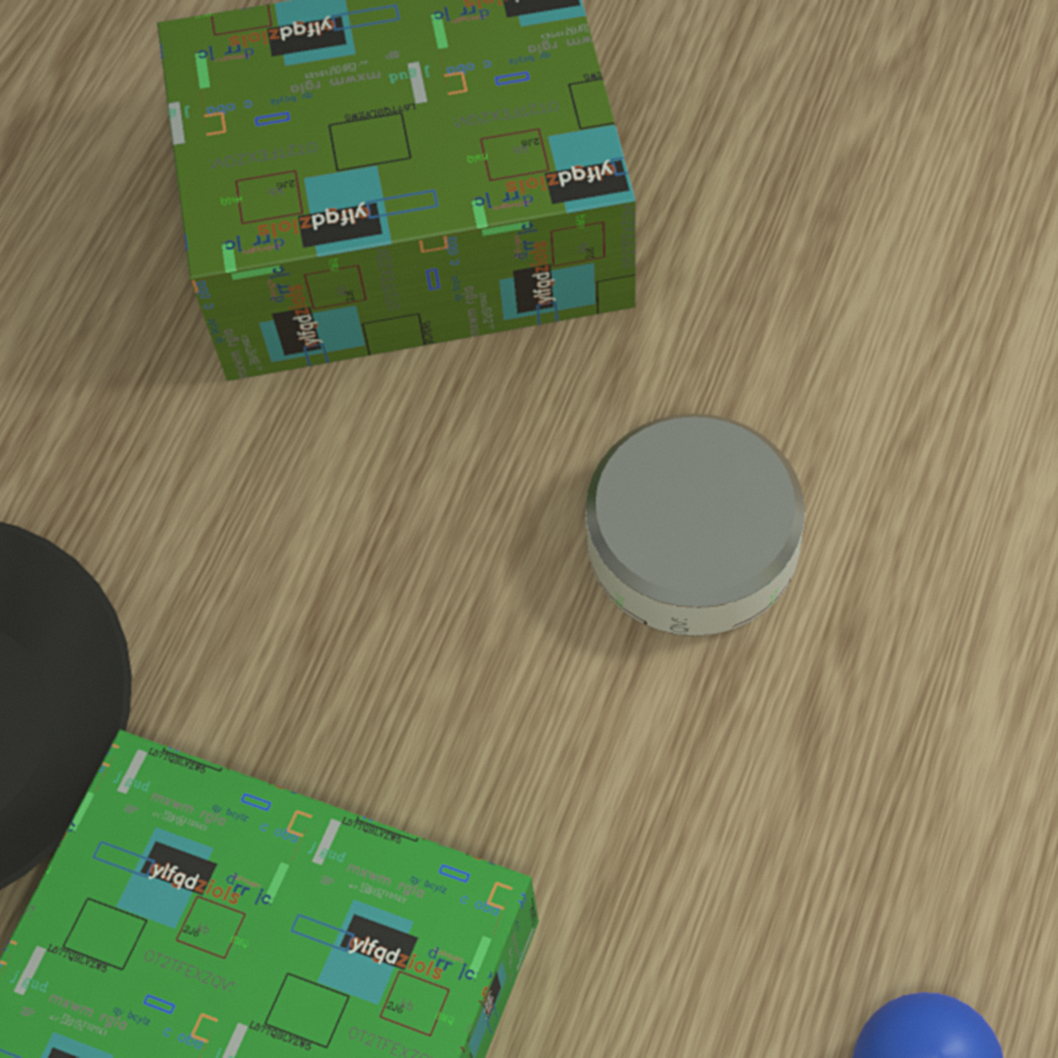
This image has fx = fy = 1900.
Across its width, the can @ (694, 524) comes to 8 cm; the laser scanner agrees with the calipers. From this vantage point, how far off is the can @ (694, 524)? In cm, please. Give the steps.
Real size = 8.0 cm (your figure)
Endpoints: (587, 524), (803, 524)
Apparent size = 803 − 587 = 216 px
Distance = focal length × real size / apparent size = 1900 × 8.0 / 216 = 70.4 cm
